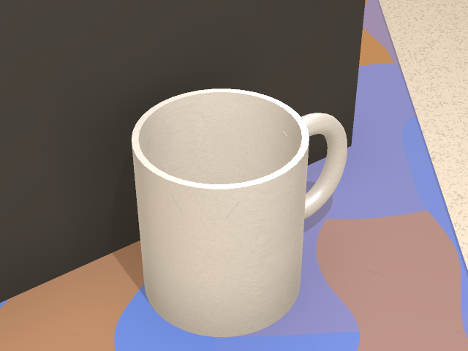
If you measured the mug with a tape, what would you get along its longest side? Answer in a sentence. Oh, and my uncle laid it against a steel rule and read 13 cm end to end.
The true length of the mug, not its pixel size, is 13 cm.
